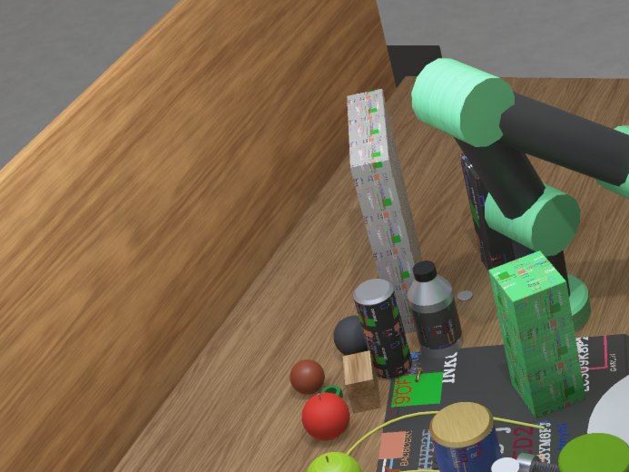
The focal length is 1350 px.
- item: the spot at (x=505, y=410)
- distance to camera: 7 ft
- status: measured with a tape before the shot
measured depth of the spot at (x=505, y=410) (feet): 7
